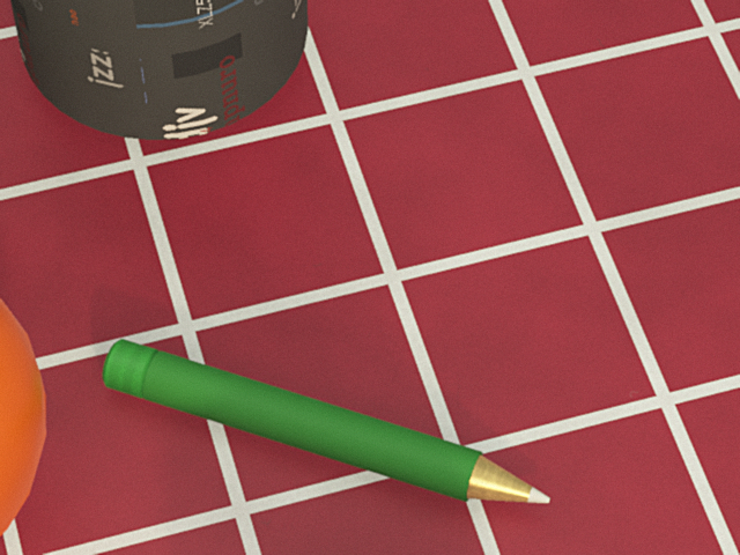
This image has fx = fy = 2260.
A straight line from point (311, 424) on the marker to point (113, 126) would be 10.1 cm long.
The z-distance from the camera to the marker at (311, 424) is 51.3 cm.
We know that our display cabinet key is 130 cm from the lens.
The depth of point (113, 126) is 56.4 cm.
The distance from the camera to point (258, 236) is 55.6 cm.
